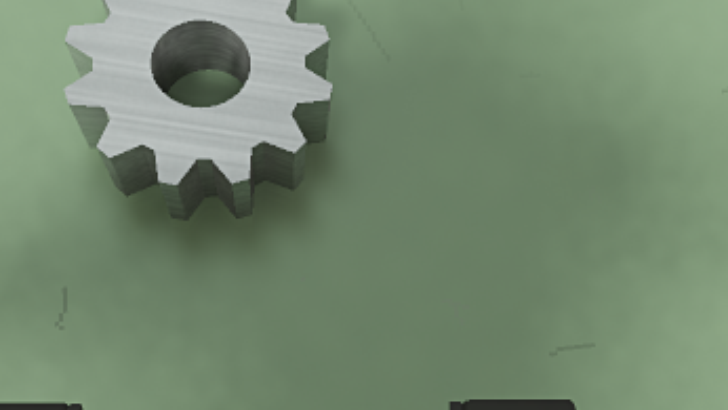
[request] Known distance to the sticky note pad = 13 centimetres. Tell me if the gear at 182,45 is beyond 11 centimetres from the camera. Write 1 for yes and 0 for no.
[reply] 1
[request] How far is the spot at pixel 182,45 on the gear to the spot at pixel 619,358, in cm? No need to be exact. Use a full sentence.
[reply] Taking depth into account, the spot at pixel 182,45 on the gear and the spot at pixel 619,358 are 10 centimetres apart.
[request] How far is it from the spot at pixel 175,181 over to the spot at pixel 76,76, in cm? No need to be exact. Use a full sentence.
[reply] The 3D distance between the spot at pixel 175,181 and the spot at pixel 76,76 comes to 4 centimetres.
